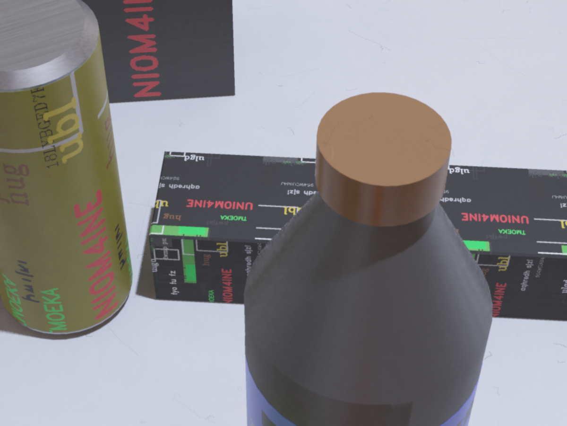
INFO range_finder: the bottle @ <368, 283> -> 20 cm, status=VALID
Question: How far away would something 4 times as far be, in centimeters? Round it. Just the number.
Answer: 80

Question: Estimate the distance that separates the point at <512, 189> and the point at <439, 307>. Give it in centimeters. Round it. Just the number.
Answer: 14

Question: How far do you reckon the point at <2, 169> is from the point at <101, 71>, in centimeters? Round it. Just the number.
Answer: 3

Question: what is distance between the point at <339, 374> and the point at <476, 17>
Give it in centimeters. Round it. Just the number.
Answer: 27

